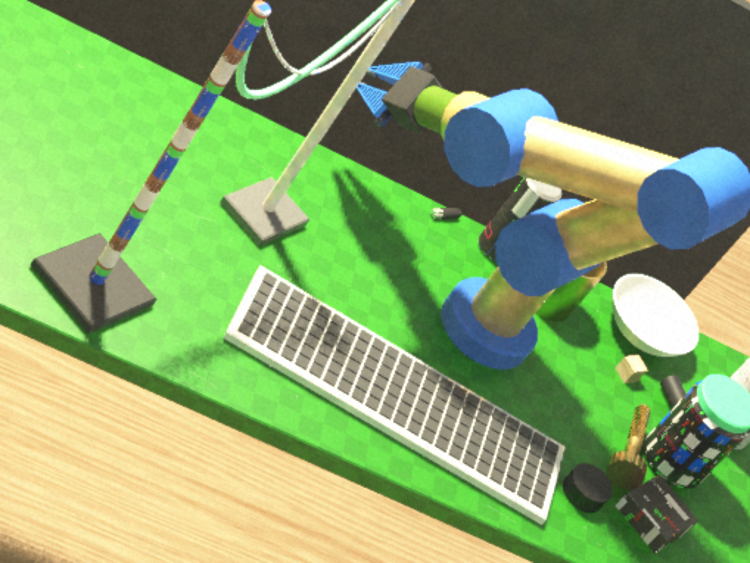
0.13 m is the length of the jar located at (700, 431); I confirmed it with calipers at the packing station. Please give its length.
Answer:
0.13 m
